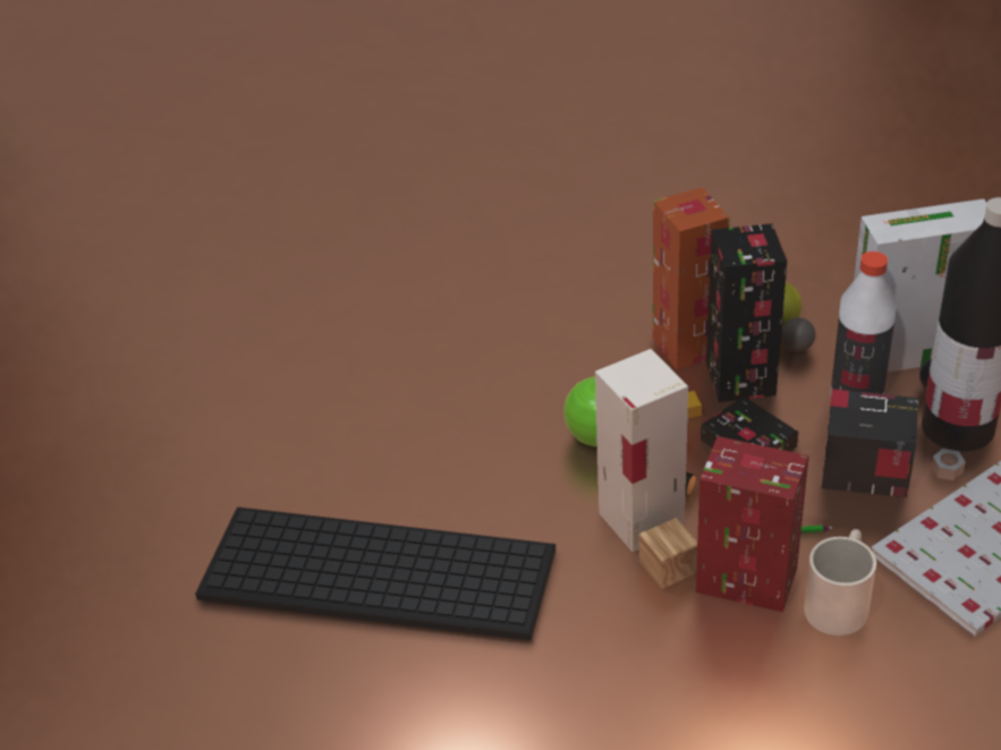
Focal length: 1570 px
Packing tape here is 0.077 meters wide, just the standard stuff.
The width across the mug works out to 0.07 meters.
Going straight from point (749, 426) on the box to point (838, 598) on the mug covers 0.3 meters.
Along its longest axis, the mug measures 0.1 meters.
